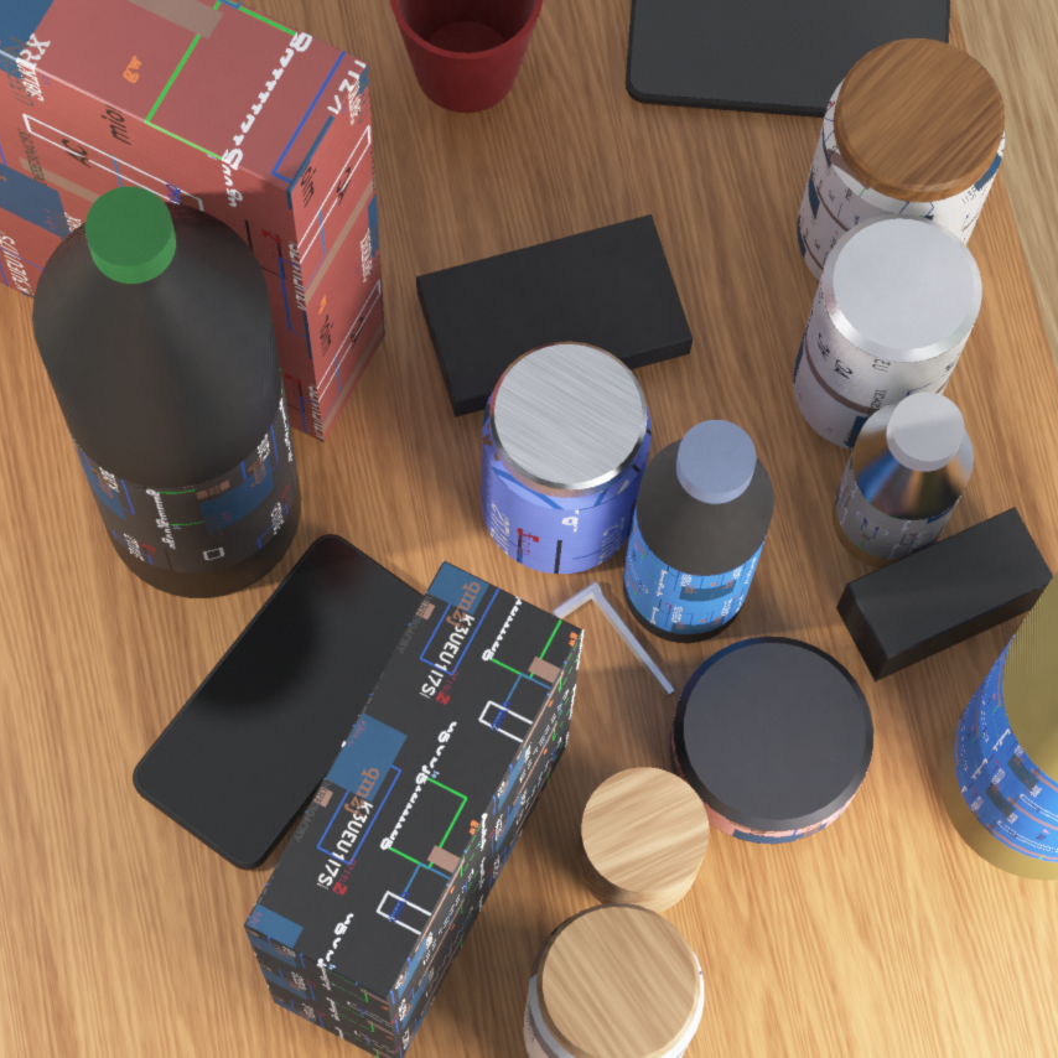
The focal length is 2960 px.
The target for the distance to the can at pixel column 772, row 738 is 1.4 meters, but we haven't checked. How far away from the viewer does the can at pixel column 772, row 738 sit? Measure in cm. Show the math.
Actual size: about 8.4 cm
Edges: (696, 792), (854, 679)
Size in pixels = sqrt((854 - 696)^2 + (792 - 679)^2) = 194 px
Distance from the camera = focal length * actual size / size in pixels = 2960 * 8.4 / 194 = 128.2 cm
